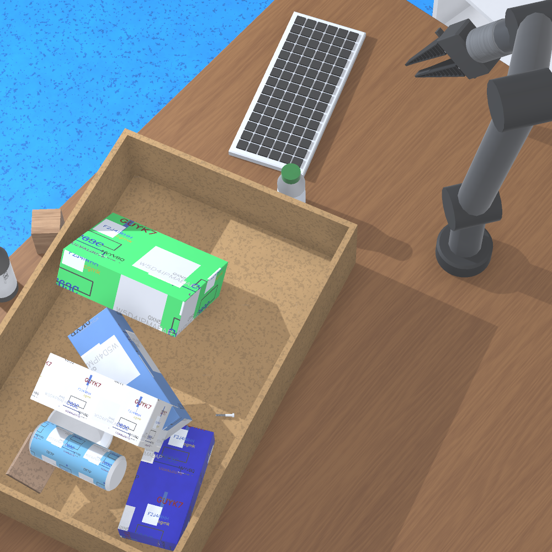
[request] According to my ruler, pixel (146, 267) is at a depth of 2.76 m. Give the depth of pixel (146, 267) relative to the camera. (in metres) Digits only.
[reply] 2.76
